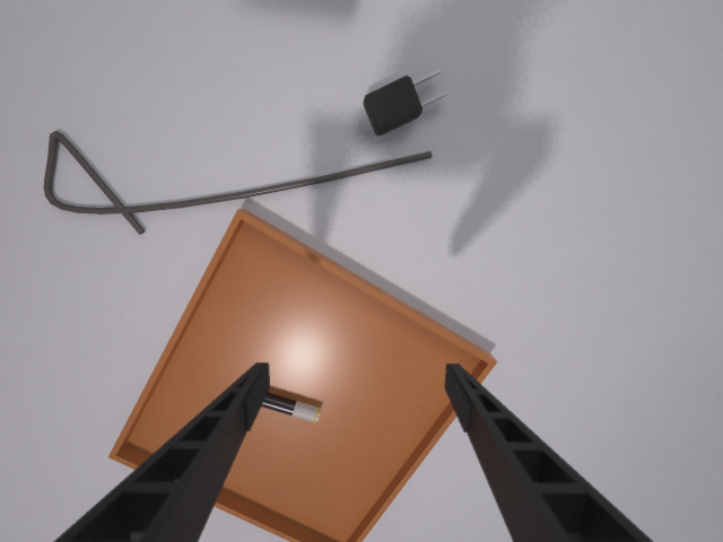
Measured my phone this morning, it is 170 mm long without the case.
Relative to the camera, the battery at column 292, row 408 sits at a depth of 241 mm.
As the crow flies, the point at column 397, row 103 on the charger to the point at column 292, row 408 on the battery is 212 mm.
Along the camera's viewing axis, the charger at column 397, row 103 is 194 mm out.
